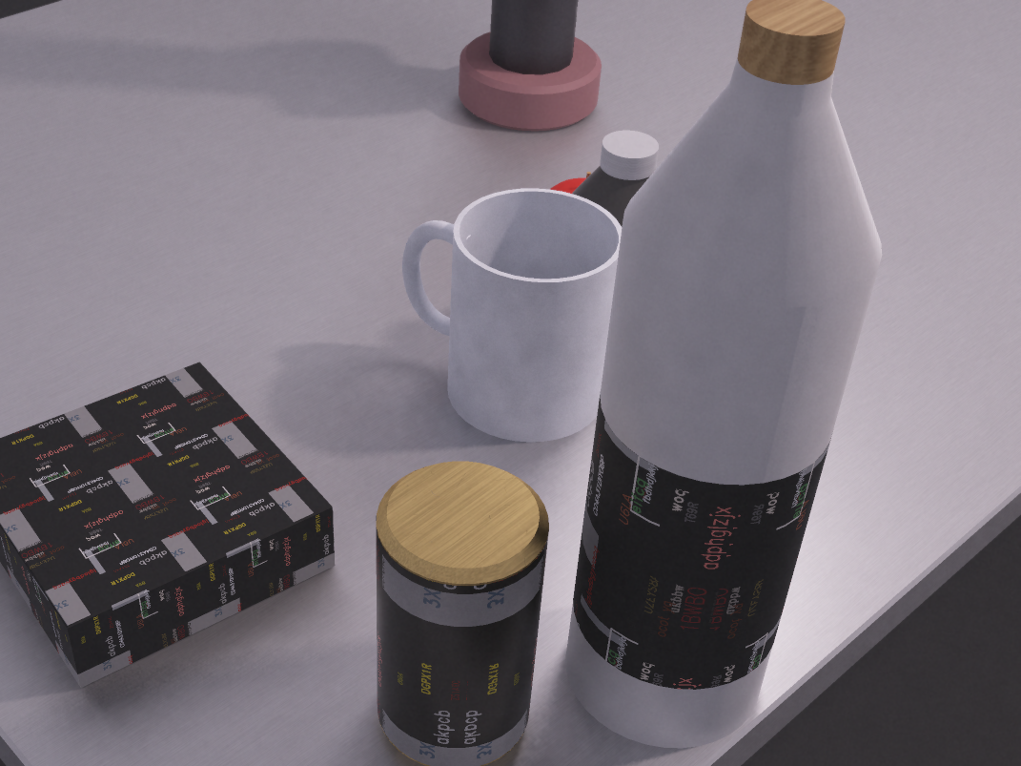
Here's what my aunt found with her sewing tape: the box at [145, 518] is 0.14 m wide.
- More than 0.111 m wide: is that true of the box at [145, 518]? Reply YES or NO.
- YES
